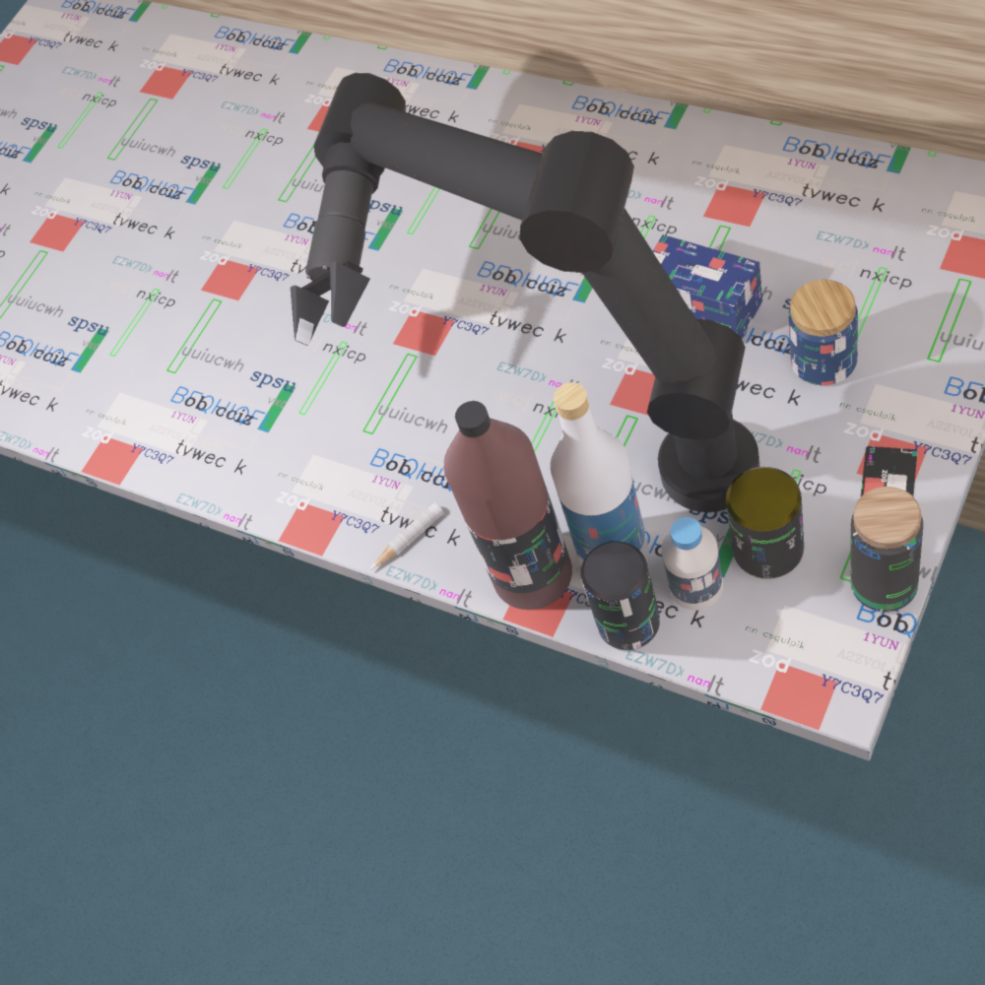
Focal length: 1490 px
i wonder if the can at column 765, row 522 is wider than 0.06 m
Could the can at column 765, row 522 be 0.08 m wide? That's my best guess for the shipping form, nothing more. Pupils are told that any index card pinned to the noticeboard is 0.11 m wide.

Yes

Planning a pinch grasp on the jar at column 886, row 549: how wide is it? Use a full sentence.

The jar at column 886, row 549 measures 0.06 m across.

